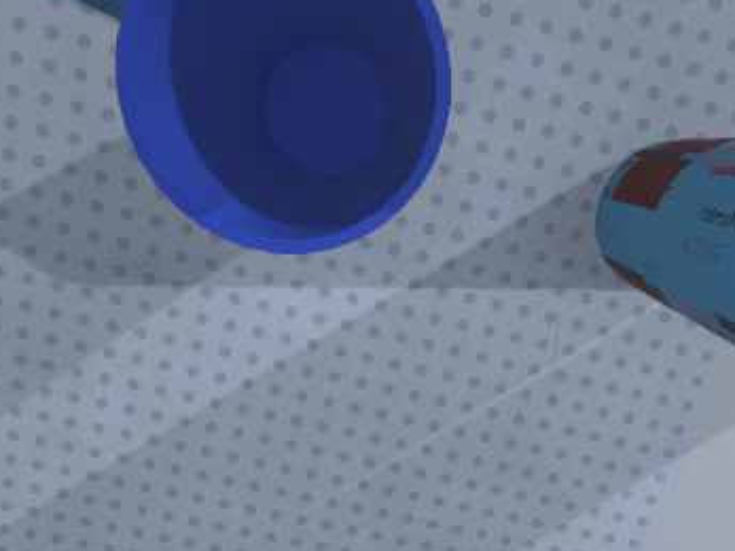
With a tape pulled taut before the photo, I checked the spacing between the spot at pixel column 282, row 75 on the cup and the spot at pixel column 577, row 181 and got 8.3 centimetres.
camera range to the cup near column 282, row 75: 18.7 centimetres.
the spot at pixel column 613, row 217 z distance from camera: 17.4 centimetres.
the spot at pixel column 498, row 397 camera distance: 20.3 centimetres.
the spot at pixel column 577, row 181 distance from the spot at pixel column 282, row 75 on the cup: 8.3 centimetres.
